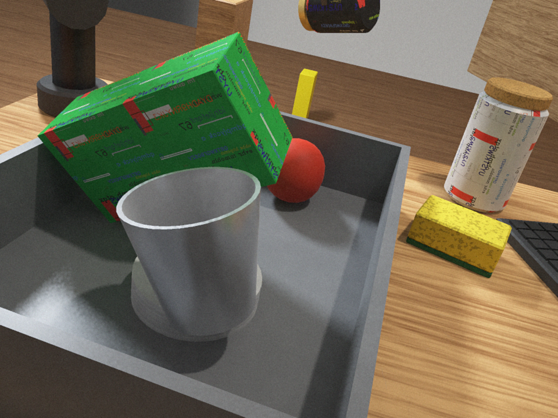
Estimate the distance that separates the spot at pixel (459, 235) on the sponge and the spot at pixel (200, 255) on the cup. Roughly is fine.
31 centimetres.
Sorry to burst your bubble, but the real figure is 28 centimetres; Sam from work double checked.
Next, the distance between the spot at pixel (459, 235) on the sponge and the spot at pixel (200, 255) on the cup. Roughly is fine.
28 centimetres.
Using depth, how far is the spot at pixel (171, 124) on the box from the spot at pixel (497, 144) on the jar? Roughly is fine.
35 centimetres.
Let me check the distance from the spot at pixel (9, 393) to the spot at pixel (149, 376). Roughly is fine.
8 centimetres.
